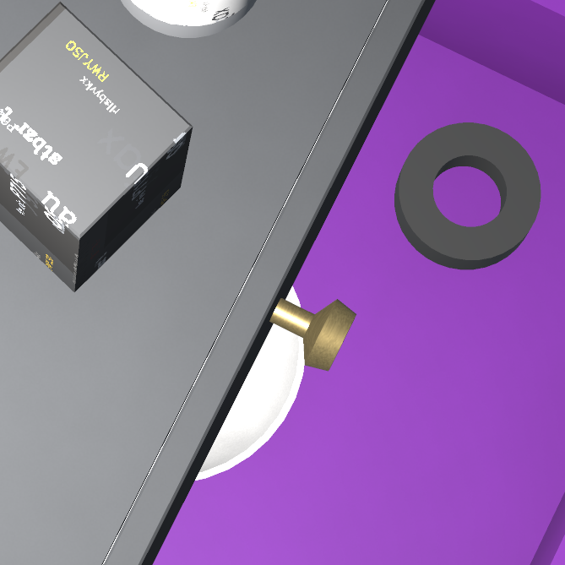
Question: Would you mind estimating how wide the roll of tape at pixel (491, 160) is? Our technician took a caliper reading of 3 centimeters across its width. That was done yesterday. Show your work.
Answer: Real size = 3.0 cm (your figure)
Answer: 3.0 cm
